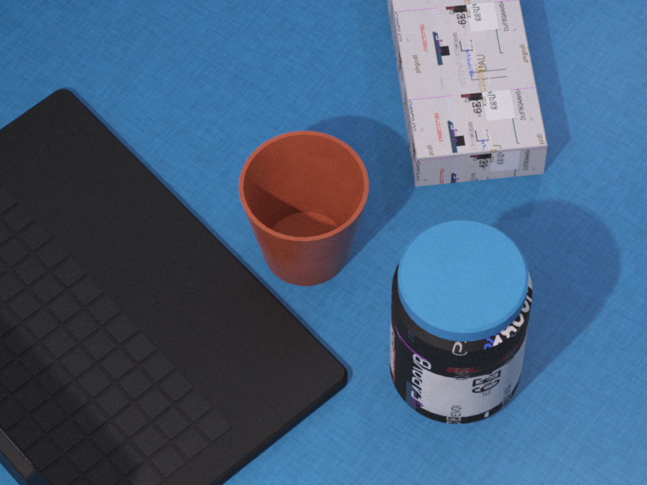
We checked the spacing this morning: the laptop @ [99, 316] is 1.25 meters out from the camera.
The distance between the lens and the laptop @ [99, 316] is 1.25 meters.
